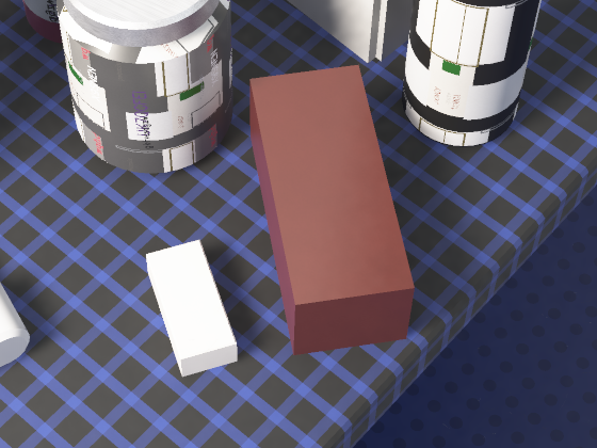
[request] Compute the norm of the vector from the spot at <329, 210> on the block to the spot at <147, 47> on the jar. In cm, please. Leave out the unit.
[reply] 10
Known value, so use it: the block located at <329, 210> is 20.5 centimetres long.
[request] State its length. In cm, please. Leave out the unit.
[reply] 20.5
